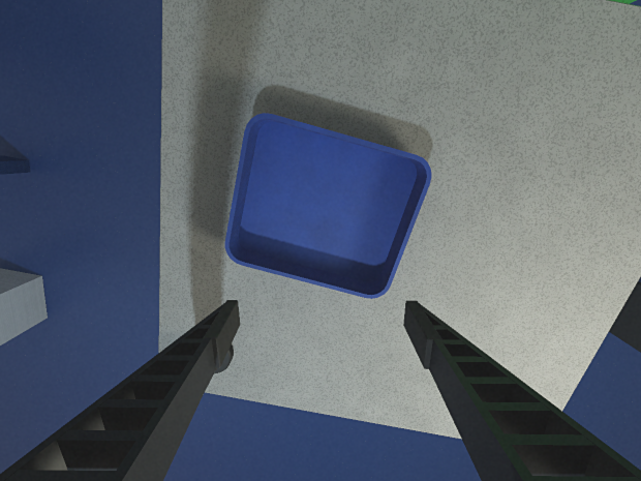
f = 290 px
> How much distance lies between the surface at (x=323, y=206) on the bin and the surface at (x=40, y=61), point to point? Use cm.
~136.5 centimetres.
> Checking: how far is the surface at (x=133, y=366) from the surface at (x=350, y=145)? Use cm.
~167.3 centimetres.
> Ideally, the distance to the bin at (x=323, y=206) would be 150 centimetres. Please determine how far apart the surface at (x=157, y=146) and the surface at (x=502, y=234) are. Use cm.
~123.1 centimetres.
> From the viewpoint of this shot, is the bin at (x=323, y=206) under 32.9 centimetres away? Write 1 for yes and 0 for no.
0
